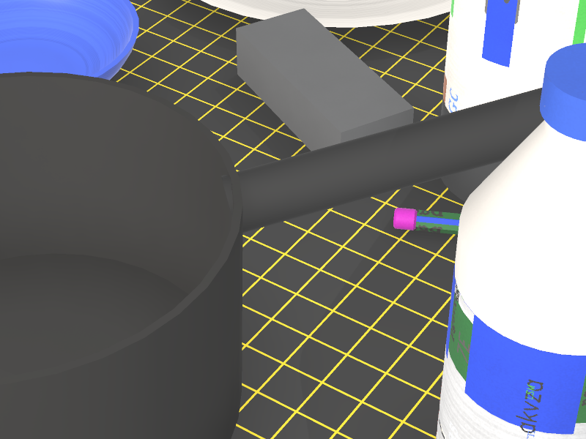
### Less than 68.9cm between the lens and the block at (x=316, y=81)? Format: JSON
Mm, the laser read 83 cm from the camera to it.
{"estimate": false}

